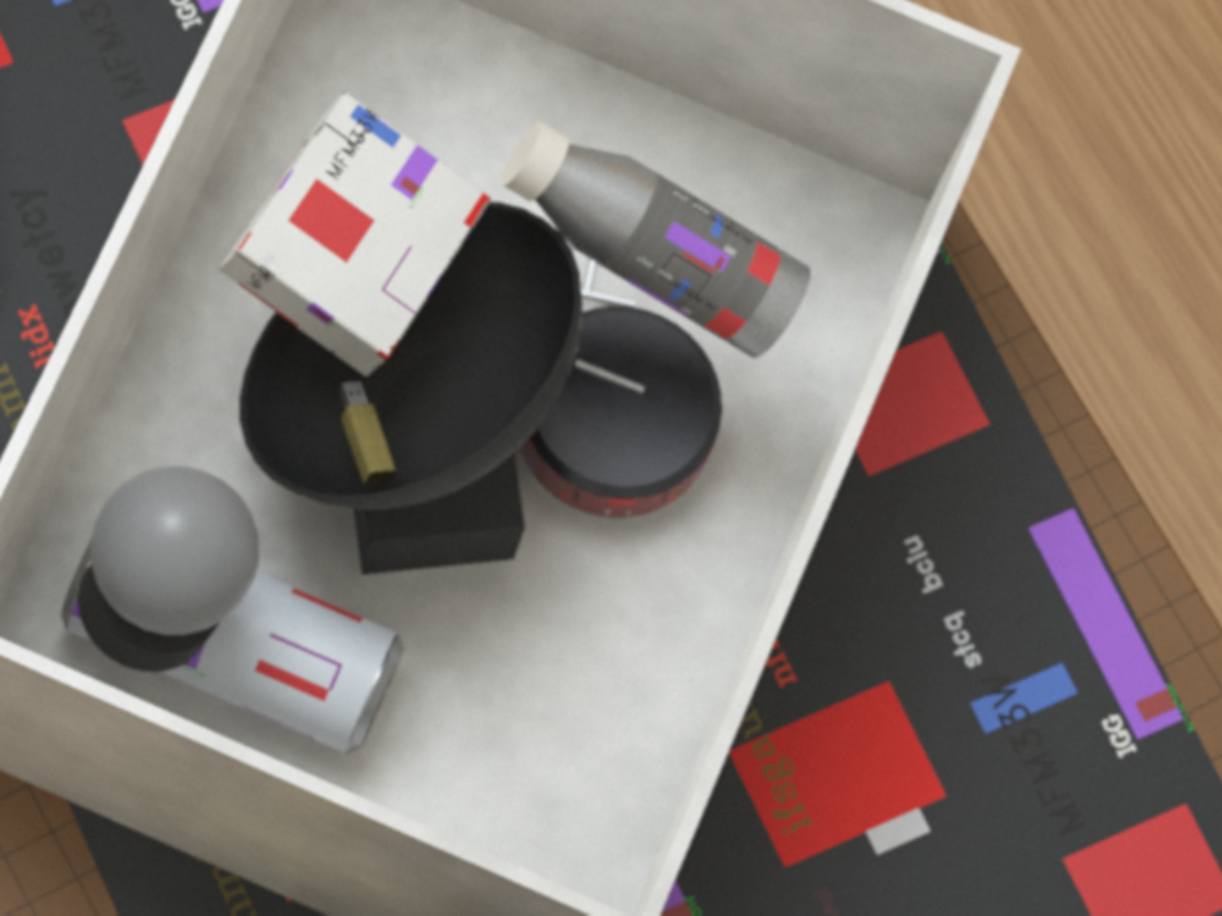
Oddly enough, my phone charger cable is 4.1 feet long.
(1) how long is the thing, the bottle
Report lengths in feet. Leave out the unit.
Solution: 0.4
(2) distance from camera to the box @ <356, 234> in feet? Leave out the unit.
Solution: 7
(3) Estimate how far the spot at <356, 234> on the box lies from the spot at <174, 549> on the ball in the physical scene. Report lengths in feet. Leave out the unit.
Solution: 0.5
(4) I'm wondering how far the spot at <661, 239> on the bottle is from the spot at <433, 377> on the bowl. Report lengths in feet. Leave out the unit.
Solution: 0.4
